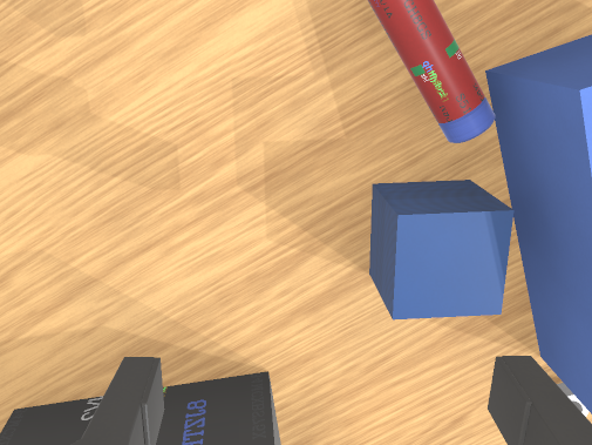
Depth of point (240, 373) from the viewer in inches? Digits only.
9.1
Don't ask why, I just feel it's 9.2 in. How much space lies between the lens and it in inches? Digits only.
9.1
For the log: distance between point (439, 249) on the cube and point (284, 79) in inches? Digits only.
3
